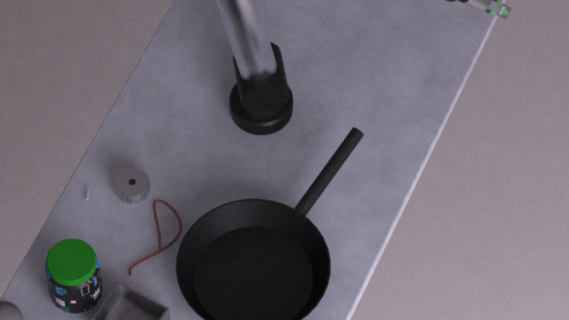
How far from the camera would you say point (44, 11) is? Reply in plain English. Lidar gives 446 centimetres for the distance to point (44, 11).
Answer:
446 centimetres, as you mentioned.
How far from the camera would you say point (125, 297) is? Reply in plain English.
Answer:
That's 343 centimetres.
